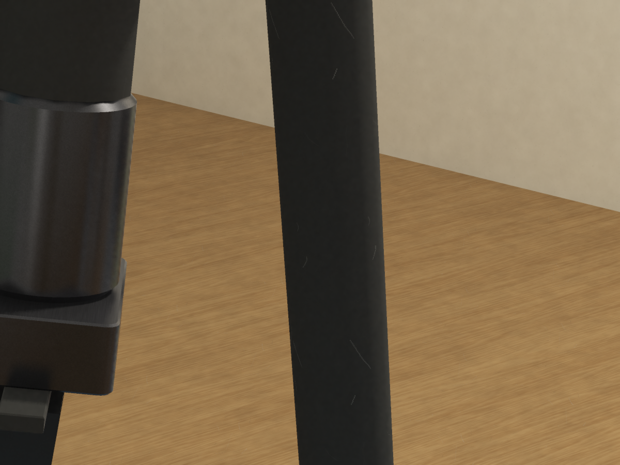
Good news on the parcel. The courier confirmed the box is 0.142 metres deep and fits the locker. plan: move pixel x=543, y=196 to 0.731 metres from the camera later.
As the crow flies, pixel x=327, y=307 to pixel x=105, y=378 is 0.325 metres.
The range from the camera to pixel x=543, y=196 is 4.762 metres.
